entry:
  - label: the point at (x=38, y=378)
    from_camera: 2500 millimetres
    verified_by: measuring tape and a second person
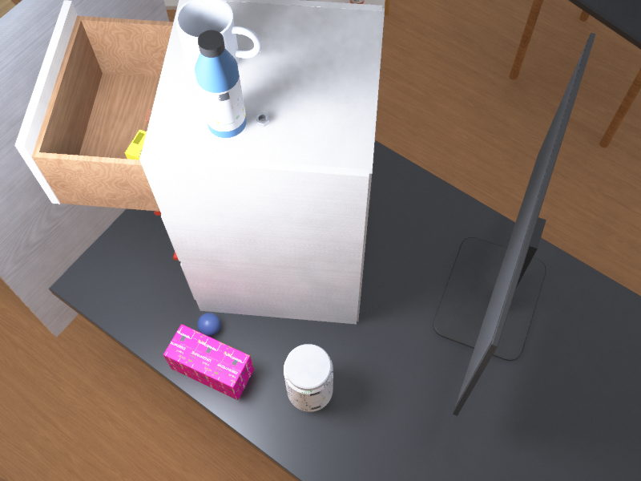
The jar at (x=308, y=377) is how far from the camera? 1461 millimetres from the camera.
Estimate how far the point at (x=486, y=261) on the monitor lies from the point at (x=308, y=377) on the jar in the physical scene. It comes to 534 millimetres.
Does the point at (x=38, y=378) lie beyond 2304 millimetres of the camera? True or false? true
